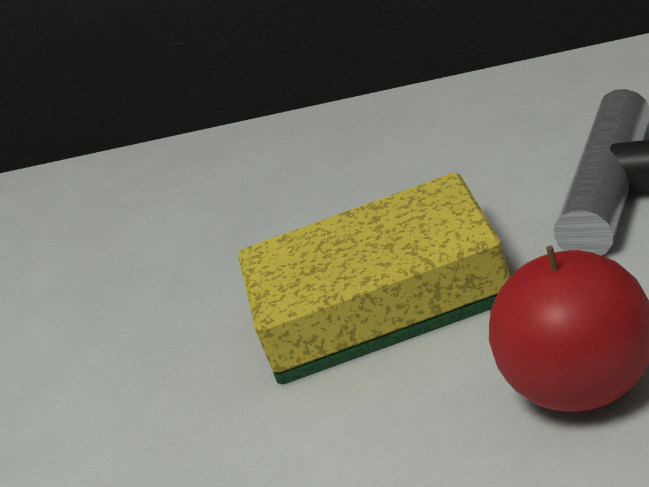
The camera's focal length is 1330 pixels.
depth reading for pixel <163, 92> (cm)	104.9
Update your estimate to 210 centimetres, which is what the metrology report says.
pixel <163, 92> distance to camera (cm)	210
